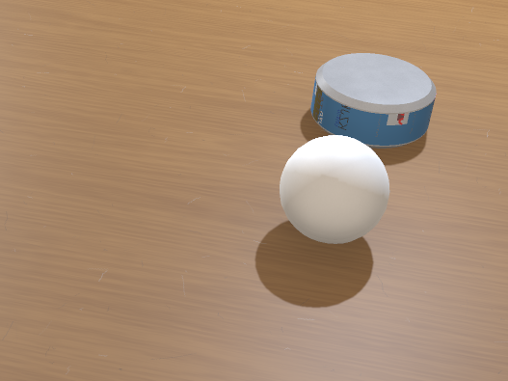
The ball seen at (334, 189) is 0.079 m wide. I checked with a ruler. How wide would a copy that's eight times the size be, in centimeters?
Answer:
63.2 cm.
